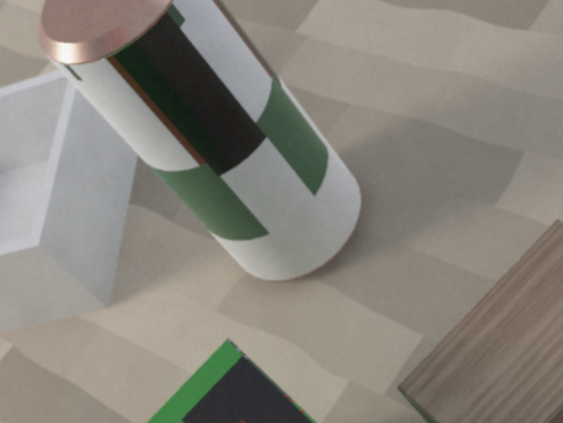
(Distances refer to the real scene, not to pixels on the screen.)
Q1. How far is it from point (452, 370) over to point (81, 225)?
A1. about 0.186 m

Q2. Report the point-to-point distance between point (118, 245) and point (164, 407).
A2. about 0.16 m

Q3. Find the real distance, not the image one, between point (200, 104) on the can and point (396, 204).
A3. about 0.101 m

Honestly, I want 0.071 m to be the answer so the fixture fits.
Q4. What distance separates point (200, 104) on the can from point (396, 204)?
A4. about 0.101 m

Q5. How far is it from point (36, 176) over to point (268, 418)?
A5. about 0.254 m

